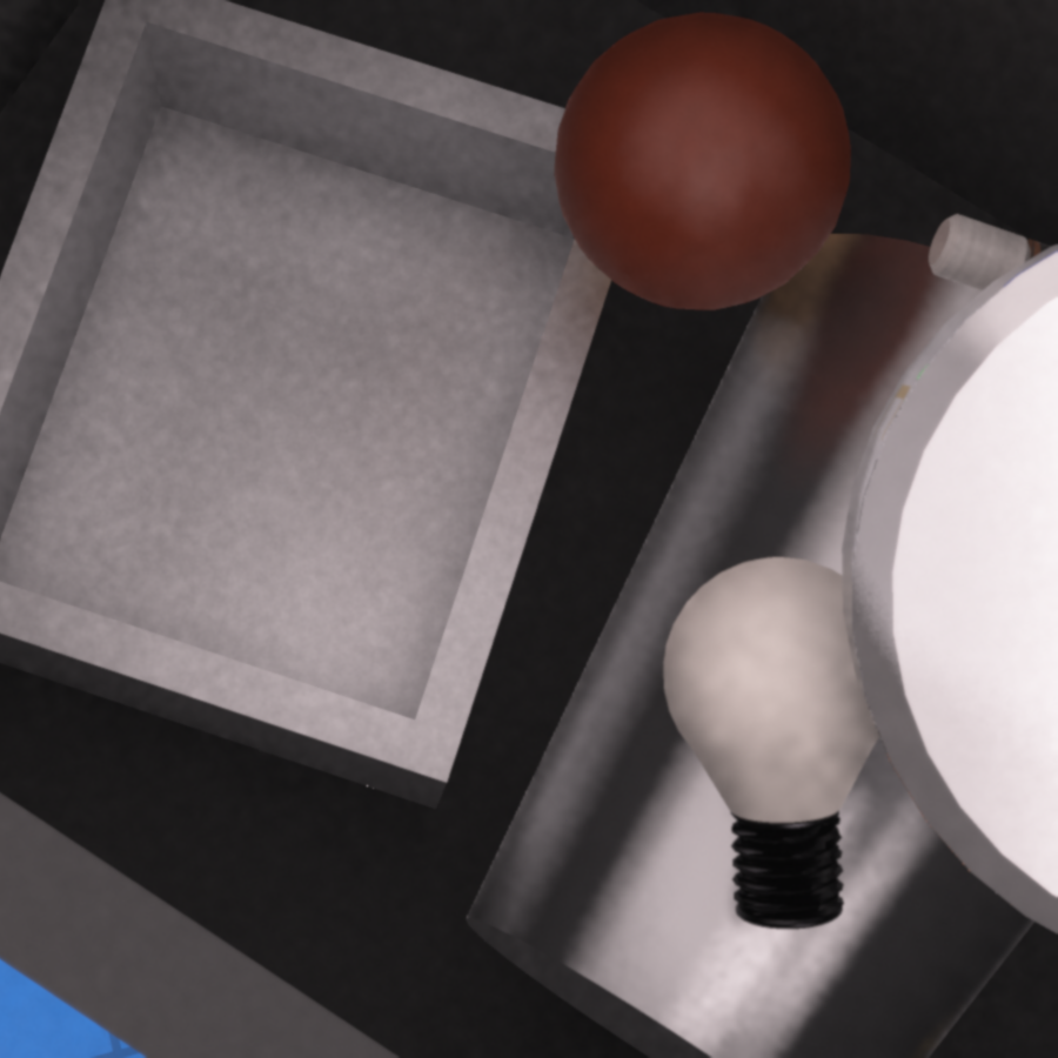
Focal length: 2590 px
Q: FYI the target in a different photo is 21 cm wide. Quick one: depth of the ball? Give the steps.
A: Real size: about 3.9 cm
Endpoints: (596, 266), (808, 54)
Size in pixels = sqrt((808 - 596)^2 + (266 - 54)^2) = 300 px
Distance from the camera = focal length * real size / size in pixels = 2590 * 3.9 / 300 = 33.7 cm
